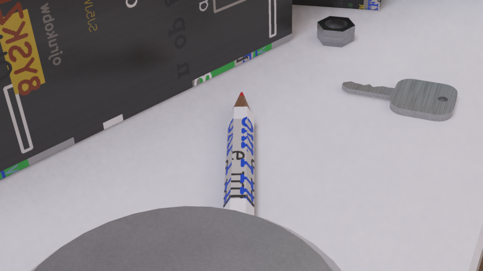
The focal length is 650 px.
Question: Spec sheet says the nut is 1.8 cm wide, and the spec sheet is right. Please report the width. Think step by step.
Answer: Real span = 1.8 cm, as given
So the width is 1.8 cm.
